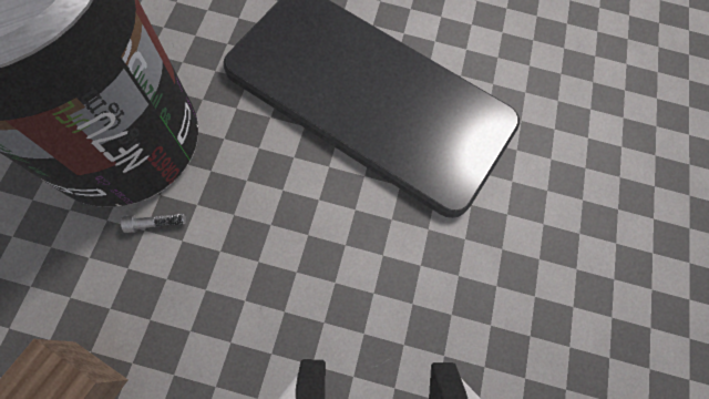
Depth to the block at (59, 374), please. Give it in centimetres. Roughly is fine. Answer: 16 cm
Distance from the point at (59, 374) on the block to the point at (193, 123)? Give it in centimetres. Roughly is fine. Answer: 12 cm
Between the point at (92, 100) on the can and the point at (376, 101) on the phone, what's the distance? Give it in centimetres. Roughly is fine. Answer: 13 cm
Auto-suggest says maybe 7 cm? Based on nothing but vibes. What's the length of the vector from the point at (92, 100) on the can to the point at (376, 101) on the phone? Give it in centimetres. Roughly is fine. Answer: 13 cm
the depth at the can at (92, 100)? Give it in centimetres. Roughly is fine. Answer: 14 cm
